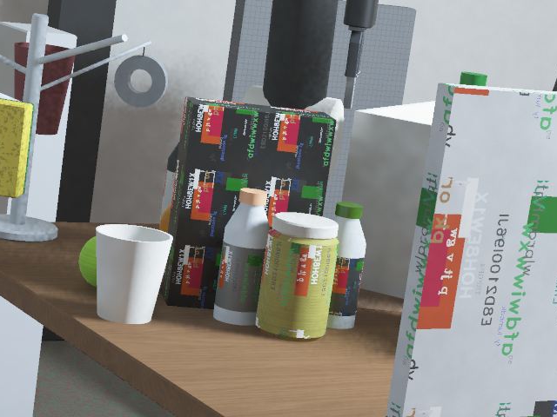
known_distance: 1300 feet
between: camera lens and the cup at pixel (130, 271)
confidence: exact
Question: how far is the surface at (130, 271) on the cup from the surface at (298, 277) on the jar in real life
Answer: Approximately 0.6 feet

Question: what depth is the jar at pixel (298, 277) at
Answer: Approximately 5.9 feet

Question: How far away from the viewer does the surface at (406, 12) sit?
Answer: Approximately 13.1 feet

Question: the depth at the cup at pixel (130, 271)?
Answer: It looks closer to 5.8 feet, so I'd double-check that 1300 feet.

